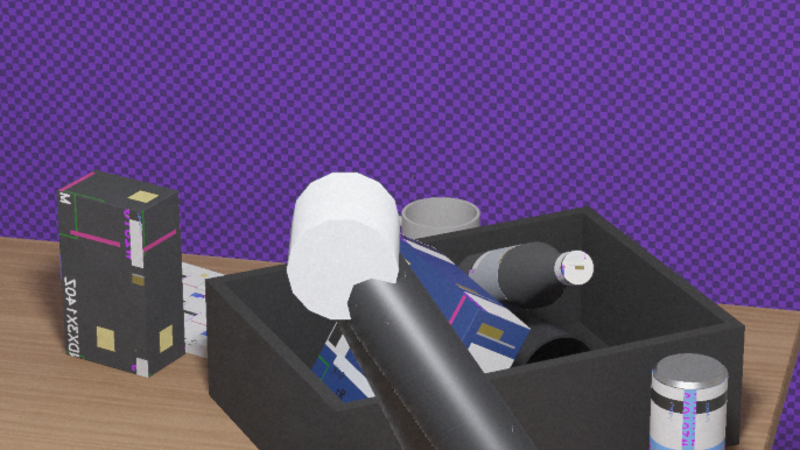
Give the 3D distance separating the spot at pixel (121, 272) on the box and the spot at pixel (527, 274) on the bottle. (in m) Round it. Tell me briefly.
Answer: Approximately 0.4 m.
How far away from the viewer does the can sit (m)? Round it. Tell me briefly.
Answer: Looks like 2.8 m.
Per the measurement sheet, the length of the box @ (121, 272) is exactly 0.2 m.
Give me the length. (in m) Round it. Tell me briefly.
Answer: 0.2 m.
